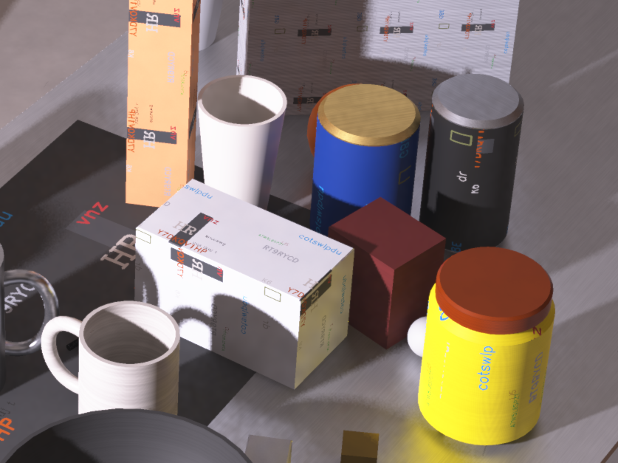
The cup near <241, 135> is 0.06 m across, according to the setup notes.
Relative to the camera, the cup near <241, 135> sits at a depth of 1.89 m.
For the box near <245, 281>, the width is 0.11 m.
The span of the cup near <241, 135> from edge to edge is 0.06 m.
